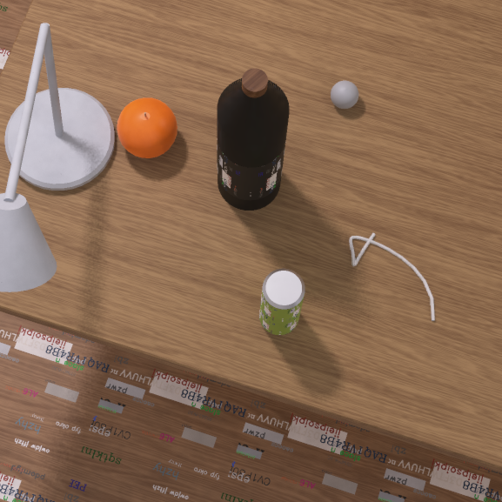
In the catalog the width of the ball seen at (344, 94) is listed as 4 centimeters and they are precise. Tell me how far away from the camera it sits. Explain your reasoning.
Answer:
Physical span = 4.0 cm (from the question)
Opposite edges: (331, 94), (358, 94)
Span in the image = 358 - 331 = 27 px
Focal length ≈ 1220 px
Distance = focal length × physical span / span in the image = 1220 × 4.0 / 27 = 180.7 cm
